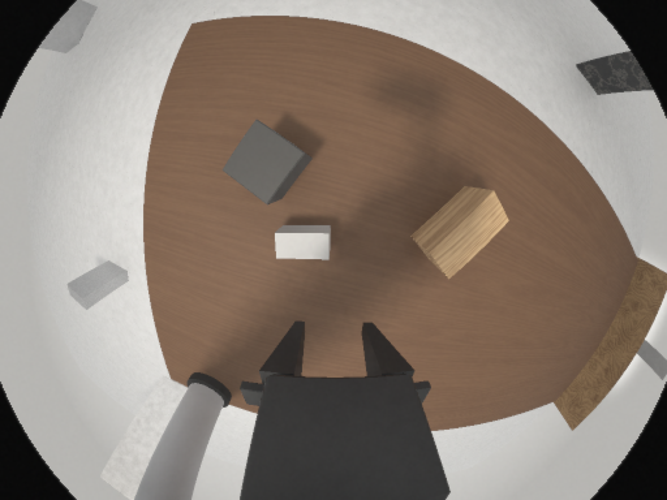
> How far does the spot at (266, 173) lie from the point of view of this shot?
roughly 15.8 cm
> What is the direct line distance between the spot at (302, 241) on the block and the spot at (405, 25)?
roughly 119 cm
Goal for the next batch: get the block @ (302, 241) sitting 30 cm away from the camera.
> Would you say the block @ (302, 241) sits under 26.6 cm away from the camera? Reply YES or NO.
YES
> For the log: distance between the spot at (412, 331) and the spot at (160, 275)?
roughly 35.3 cm
